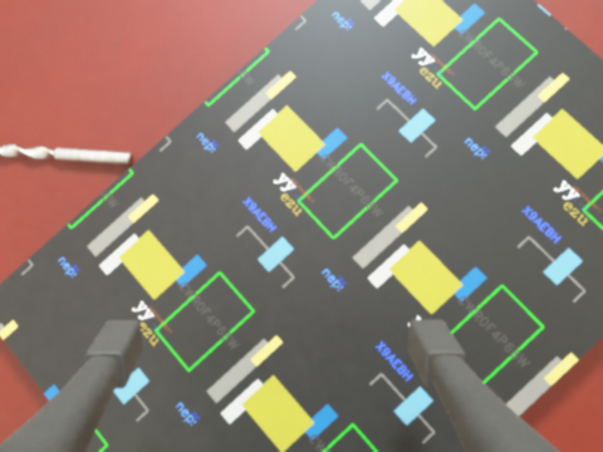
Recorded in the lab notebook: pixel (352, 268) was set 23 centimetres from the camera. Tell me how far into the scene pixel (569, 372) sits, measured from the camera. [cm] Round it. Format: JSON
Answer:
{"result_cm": 24}
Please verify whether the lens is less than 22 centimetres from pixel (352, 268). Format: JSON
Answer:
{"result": false}
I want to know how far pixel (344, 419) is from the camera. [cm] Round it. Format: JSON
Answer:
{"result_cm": 22}
